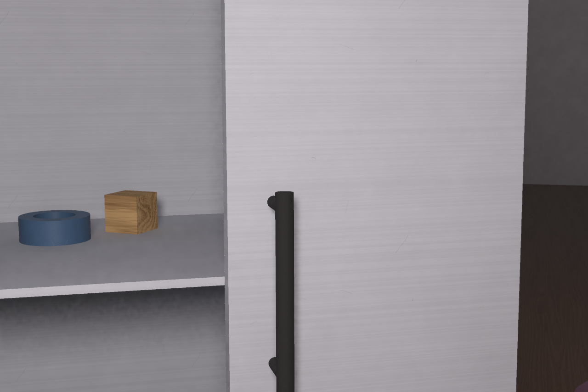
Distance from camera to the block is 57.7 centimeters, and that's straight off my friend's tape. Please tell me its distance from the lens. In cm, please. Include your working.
Distance = 57.7 cm, as given
Answer: 57.7 cm
